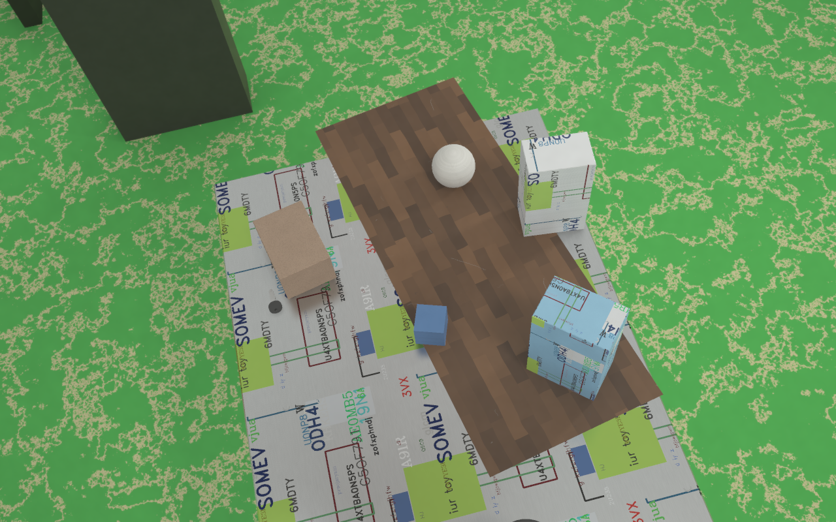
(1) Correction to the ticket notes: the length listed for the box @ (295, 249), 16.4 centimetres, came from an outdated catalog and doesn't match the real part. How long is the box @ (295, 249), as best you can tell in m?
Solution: 0.126 m
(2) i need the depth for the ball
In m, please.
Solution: 1.203 m
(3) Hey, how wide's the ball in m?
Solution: 0.065 m
